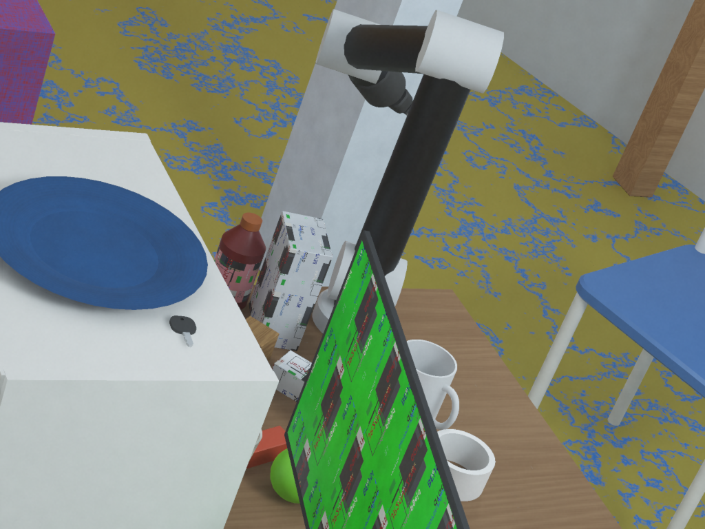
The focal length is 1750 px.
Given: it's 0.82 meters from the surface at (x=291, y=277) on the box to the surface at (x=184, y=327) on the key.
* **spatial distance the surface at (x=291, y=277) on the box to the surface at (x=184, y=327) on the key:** 0.82 meters.
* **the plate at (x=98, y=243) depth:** 1.79 meters.
